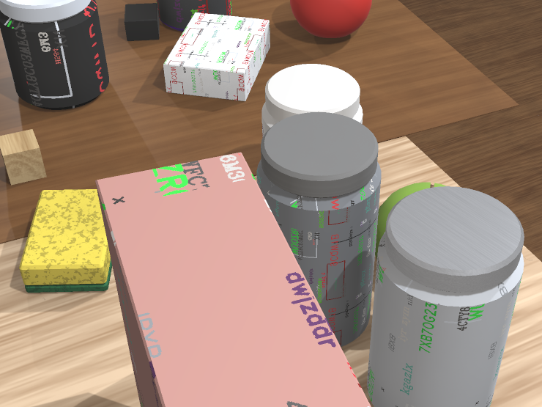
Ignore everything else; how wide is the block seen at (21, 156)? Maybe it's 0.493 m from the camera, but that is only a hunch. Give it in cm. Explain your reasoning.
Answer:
Depth ≈ 67.1 cm
Endpoints: (4, 161), (39, 152)
Size in pixels = √((39 - 4)² + (161 - 152)²) = 36 px
Focal length ≈ 880 px
Actual size = depth × size in pixels / focal length = 67.1 × 36 / 880 = 2.7 cm
